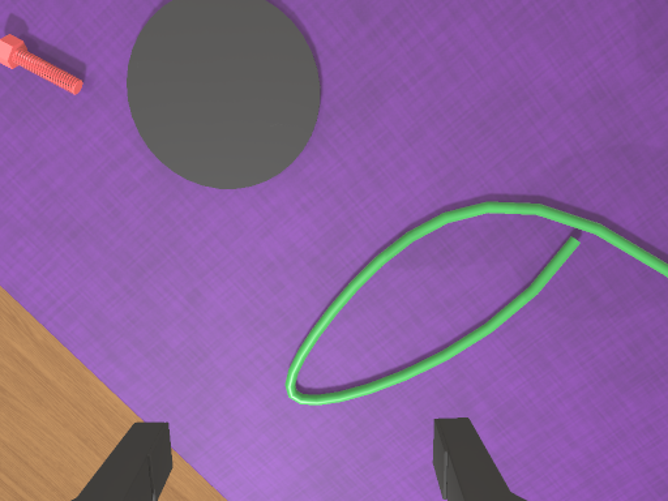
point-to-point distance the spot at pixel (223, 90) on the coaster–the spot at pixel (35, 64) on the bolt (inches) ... 3.4
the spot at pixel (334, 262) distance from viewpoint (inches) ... 11.3
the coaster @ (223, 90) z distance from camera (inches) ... 10.3
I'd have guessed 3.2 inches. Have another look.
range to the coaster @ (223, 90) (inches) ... 10.3
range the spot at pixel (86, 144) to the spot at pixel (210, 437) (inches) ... 6.9
